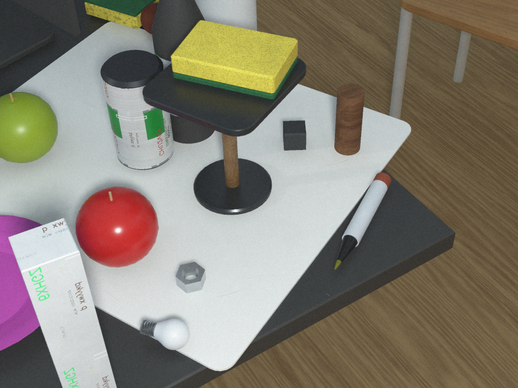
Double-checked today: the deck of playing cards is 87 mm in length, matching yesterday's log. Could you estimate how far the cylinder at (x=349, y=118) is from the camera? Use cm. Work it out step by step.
Physical size: about 8.4 cm
Edges: (347, 155), (351, 83)
Size in pixels = sqrt((351 - 347)^2 + (155 - 83)^2) = 72 px
Focal length: about 810 px
Depth = focal length * physical size / size in pixels = 810 * 8.4 / 72 = 94.5 cm
